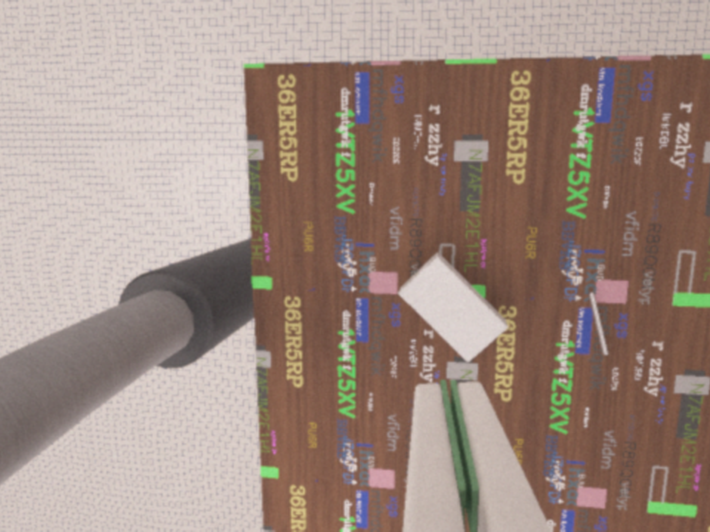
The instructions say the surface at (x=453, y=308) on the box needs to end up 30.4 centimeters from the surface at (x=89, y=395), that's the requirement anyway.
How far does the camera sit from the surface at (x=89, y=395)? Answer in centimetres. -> 30.7 centimeters
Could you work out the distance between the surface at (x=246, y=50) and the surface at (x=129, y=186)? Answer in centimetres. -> 47.9 centimeters
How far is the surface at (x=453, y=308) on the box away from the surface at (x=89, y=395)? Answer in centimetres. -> 25.4 centimeters
